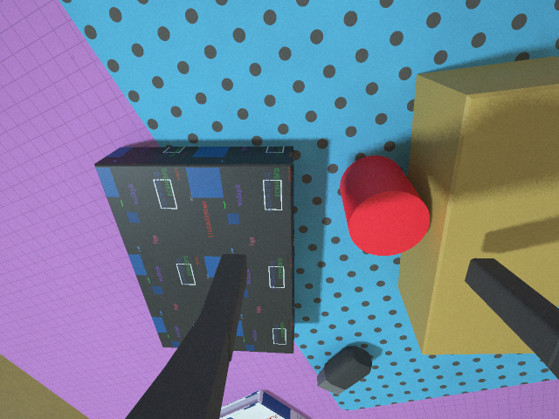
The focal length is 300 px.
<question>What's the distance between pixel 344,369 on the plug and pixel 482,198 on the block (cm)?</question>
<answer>17.6 centimetres</answer>
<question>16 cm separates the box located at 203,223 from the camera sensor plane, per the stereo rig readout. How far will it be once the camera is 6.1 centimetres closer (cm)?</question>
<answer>9.9 centimetres</answer>
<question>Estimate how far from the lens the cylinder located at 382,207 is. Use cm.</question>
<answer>13 centimetres</answer>
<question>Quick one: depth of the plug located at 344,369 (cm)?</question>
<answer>23.4 centimetres</answer>
